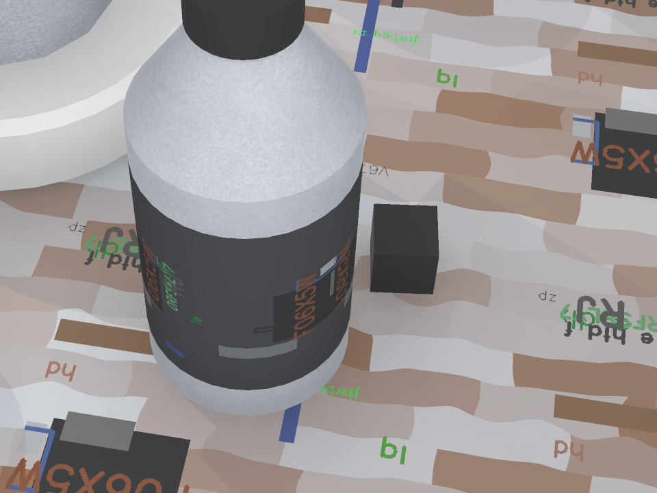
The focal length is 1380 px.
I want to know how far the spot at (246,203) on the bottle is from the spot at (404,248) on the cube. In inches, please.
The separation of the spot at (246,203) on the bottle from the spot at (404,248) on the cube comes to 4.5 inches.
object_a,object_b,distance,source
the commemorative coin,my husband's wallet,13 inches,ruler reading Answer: 4.5 inches
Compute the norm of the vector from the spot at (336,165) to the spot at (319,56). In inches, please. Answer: around 1.2 inches
